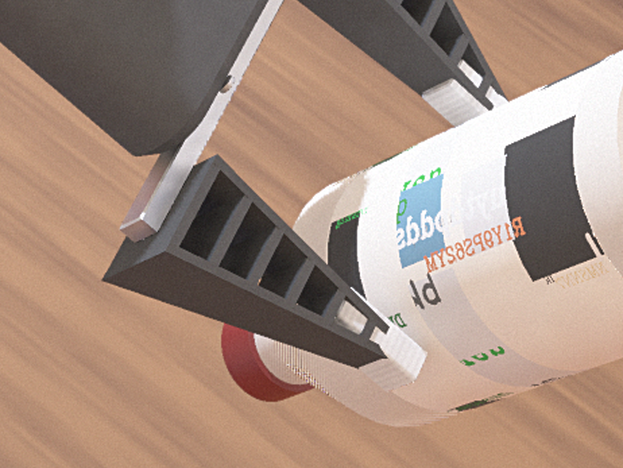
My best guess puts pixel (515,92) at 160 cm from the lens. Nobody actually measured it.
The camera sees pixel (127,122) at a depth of 71.6 cm.
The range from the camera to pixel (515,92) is 105.6 cm.
